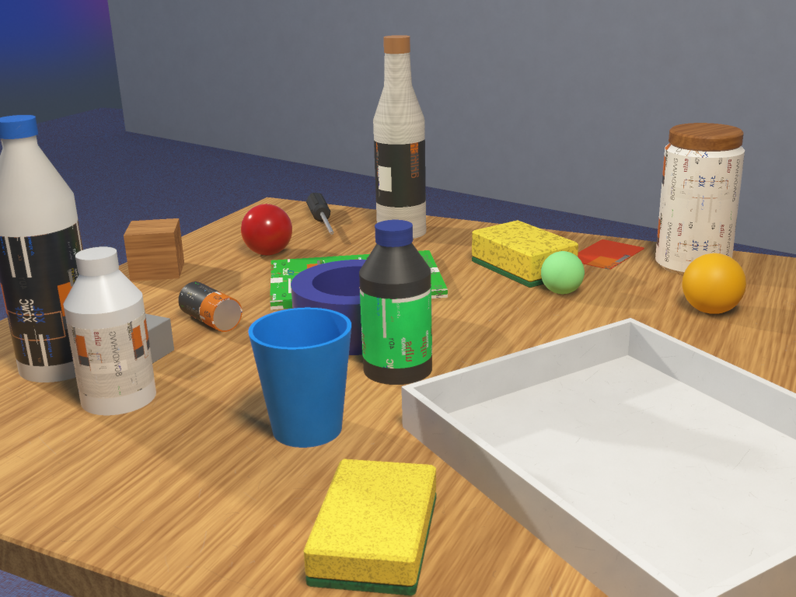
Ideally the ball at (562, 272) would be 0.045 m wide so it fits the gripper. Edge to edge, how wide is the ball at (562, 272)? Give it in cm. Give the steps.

Depth ≈ 89.7 cm
Endpoints: (541, 272), (584, 272)
Size in the image = 584 - 541 = 43 px
Focal length ≈ 910 px
Real size = depth × size in the image / focal length = 89.7 × 43 / 910 = 4.2 cm
